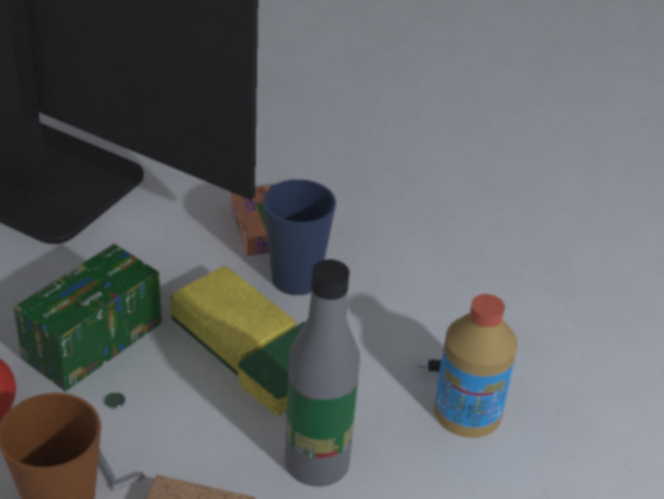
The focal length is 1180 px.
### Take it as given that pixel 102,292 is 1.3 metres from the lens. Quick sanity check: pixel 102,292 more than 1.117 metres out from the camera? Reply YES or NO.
YES

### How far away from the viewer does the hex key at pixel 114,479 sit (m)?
1.2

